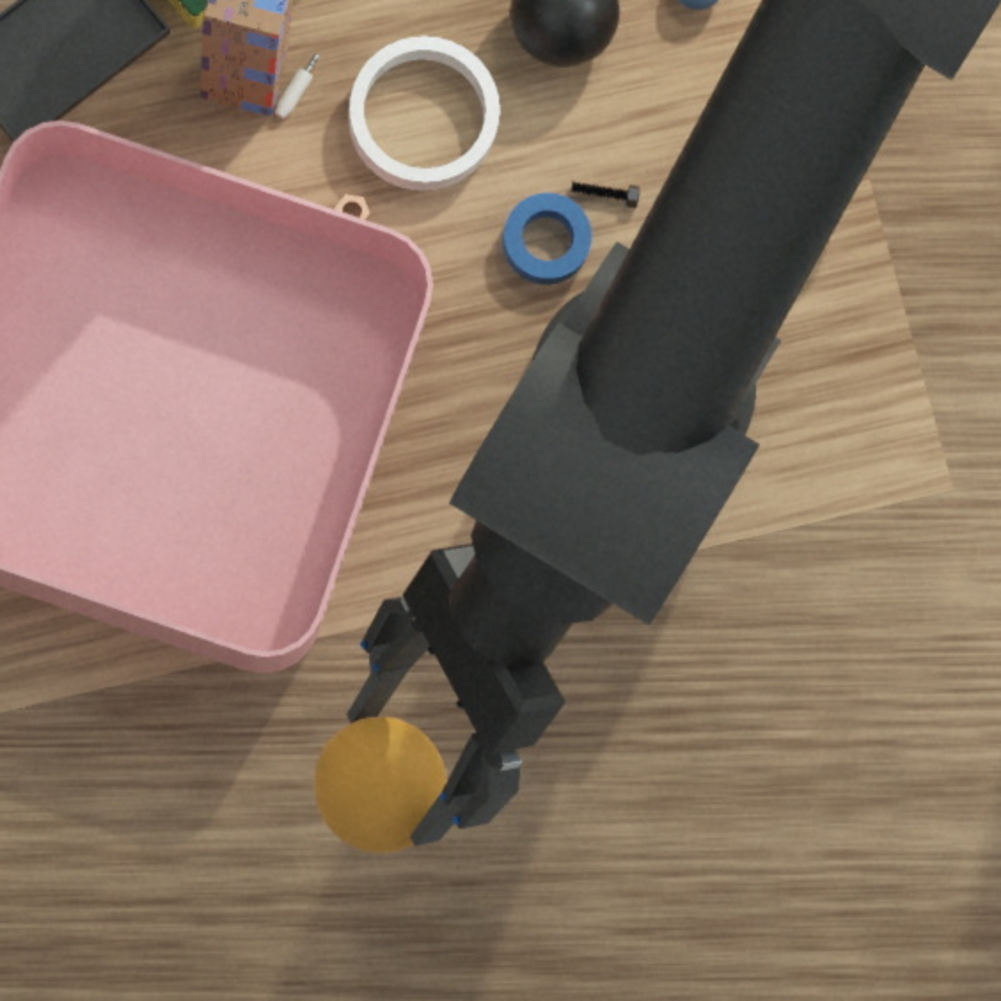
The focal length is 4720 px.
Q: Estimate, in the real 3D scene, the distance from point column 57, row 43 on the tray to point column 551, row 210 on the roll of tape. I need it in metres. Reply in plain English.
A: The straight-line distance between point column 57, row 43 on the tray and point column 551, row 210 on the roll of tape is 0.32 metres.
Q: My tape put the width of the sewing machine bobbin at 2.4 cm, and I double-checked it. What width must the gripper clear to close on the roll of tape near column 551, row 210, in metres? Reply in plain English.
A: Width-wise, the roll of tape near column 551, row 210 comes in at 0.05 metres.
